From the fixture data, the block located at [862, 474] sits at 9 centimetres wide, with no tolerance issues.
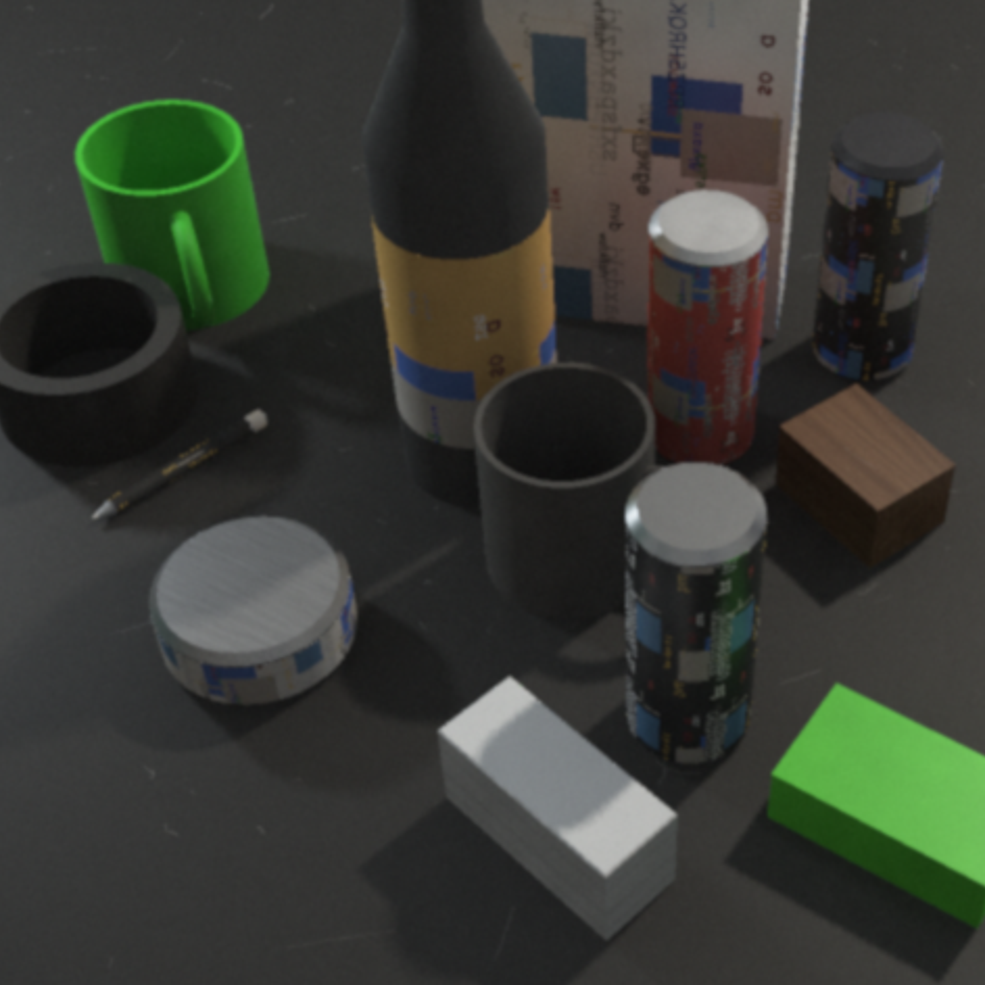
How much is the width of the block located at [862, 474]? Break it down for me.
Physical size: about 9.0 cm (as stated)
Answer: 9.0 cm
